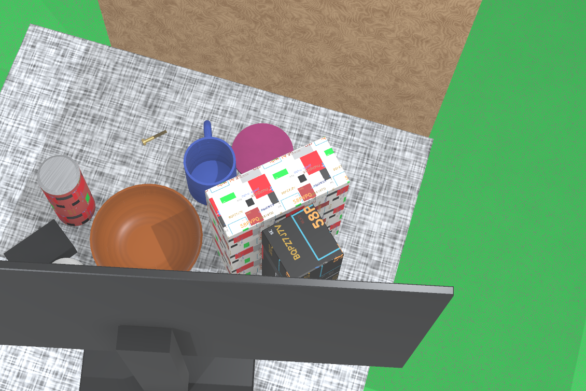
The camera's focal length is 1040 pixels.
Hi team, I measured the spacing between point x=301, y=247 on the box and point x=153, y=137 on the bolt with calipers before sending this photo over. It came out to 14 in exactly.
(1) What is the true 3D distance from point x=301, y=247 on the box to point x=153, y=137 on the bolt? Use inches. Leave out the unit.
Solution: 14
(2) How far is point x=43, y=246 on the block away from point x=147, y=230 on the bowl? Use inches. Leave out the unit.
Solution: 5.5
